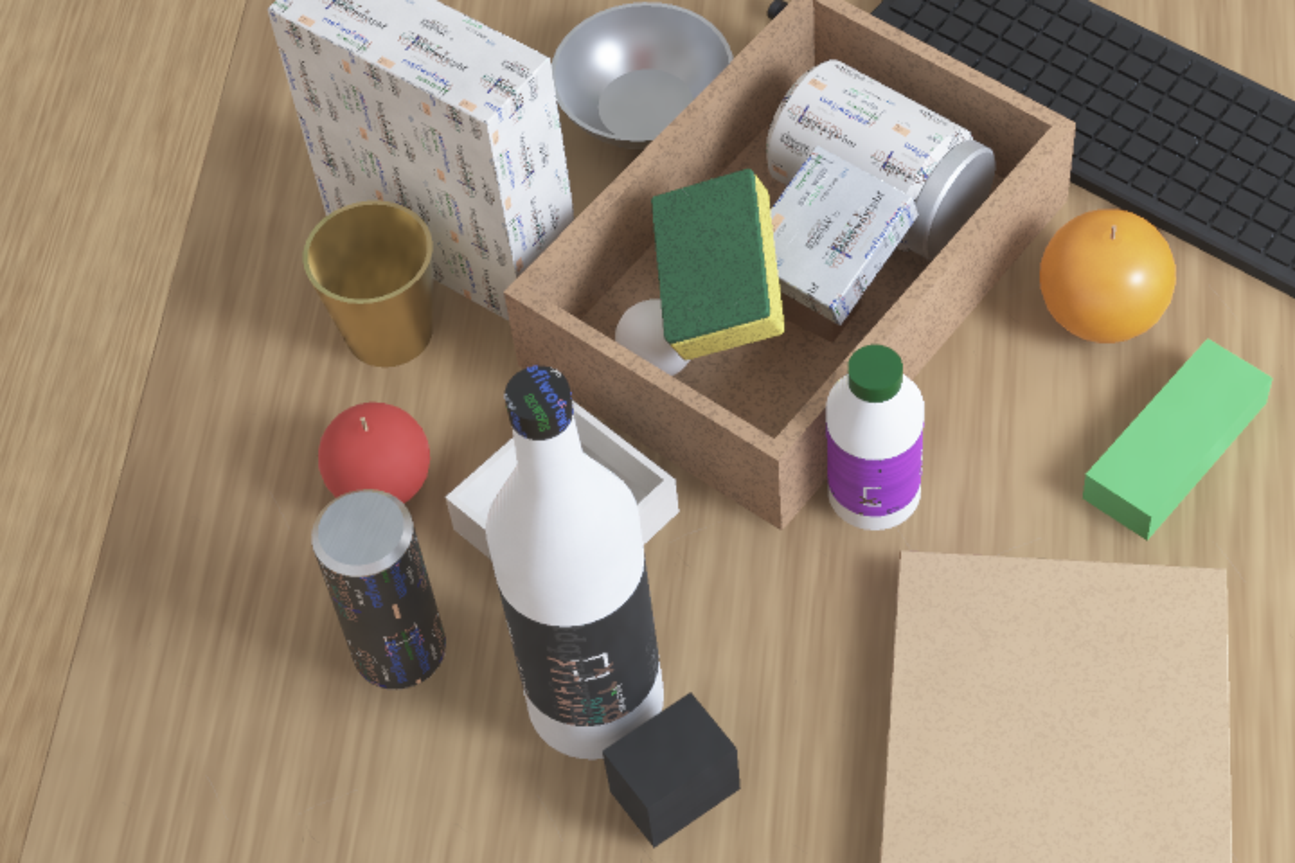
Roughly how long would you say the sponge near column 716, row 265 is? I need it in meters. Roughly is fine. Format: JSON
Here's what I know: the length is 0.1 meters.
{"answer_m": 0.1}

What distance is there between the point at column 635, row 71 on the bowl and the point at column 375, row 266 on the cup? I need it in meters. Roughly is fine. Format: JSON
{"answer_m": 0.2}

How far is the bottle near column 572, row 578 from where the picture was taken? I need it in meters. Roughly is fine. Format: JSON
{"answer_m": 1.2}

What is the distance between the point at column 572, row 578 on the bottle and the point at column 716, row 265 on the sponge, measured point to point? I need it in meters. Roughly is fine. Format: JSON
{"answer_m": 0.3}

